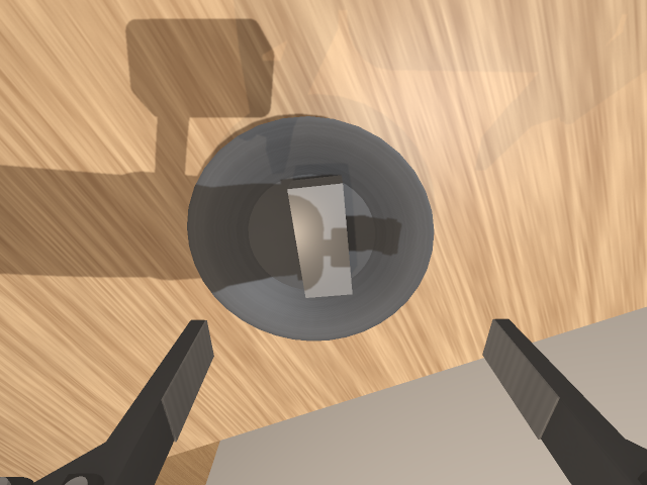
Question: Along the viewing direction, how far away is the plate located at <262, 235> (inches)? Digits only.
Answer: 8

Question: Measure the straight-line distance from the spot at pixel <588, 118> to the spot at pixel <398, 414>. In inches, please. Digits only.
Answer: 23.8

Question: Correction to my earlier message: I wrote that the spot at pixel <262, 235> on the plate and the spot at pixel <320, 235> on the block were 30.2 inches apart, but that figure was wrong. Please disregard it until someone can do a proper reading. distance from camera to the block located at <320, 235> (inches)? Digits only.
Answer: 7

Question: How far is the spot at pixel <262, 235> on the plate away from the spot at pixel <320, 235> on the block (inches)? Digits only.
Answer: 1.9

